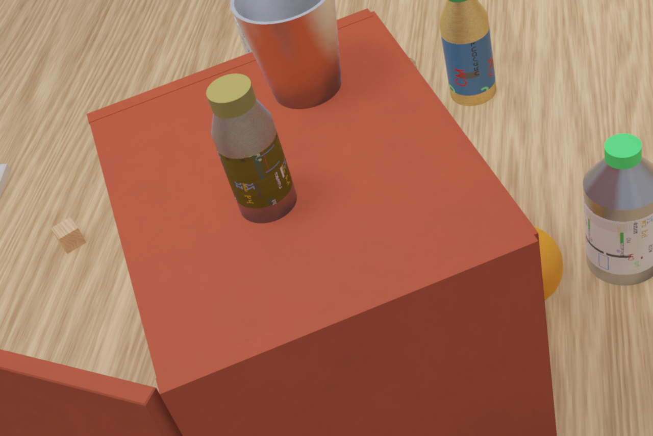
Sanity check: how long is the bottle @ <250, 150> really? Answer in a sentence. It's about 4.3 inches long.
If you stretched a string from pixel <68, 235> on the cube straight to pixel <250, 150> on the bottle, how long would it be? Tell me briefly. Estimated: 19 inches.
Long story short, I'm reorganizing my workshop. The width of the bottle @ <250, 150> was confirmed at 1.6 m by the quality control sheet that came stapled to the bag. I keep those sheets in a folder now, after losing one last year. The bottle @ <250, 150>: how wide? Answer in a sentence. Roughly 1.6 inches. The 1.6 m figure must have the wrong number or unit.
